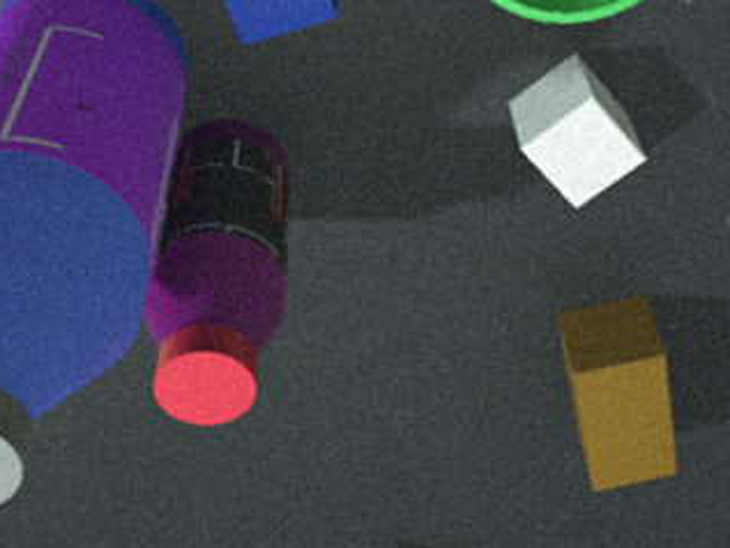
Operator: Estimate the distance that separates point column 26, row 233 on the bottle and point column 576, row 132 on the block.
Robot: 199 millimetres
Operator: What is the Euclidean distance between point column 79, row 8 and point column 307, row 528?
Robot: 303 millimetres
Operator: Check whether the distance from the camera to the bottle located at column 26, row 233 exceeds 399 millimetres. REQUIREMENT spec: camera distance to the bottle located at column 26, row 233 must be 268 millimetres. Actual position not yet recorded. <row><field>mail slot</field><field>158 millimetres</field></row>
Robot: No
